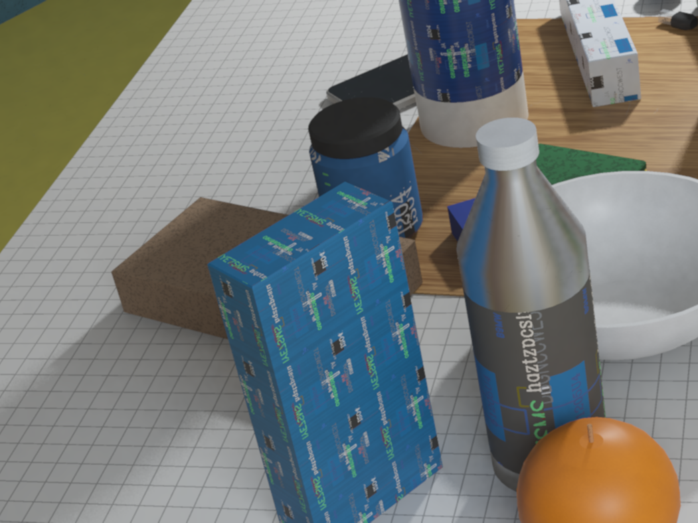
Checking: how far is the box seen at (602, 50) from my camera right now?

1162 millimetres

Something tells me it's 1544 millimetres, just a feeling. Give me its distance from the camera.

1162 millimetres

